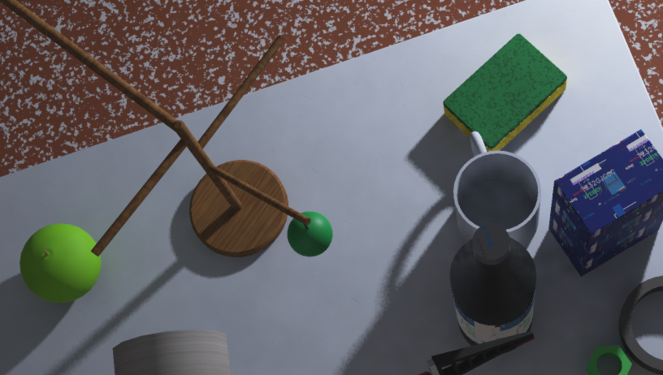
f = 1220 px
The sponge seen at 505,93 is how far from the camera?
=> 1.286 m
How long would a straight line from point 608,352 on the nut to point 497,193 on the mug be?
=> 0.203 m
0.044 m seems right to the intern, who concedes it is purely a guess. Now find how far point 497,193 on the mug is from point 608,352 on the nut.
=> 0.203 m
